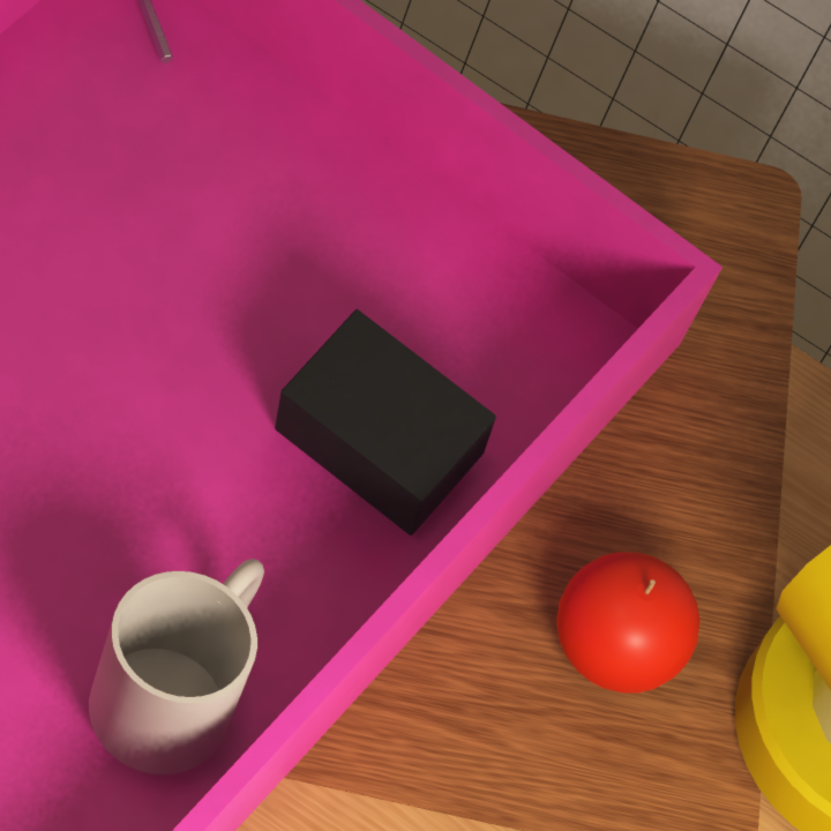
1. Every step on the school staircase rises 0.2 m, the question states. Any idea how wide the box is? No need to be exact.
About 0.1 m.
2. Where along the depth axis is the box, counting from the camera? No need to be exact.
About 1.5 m.
